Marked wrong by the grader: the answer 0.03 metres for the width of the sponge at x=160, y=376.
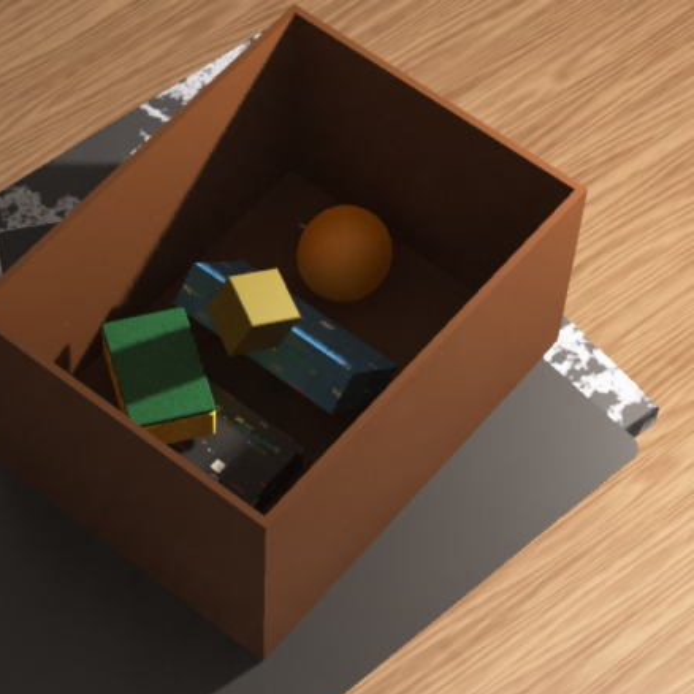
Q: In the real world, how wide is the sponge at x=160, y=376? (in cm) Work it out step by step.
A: Distance from the camera ≈ 205.3 cm
Opposite edges: (116, 390), (202, 366)
Size in the image = √((202 - 116)² + (390 - 366)²) = 89 px
Focal length ≈ 2510 px
Actual size = distance from the camera × size in the image / focal length = 205.3 × 89 / 2510 = 7.3 cm
